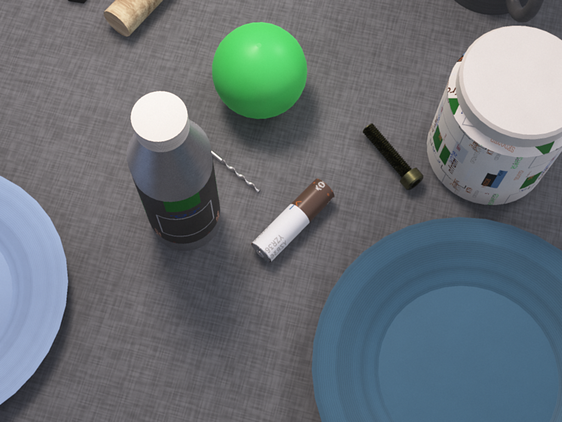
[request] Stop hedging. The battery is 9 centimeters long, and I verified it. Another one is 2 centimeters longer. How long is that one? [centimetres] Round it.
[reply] 11 centimeters
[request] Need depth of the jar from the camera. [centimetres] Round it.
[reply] about 68 centimeters
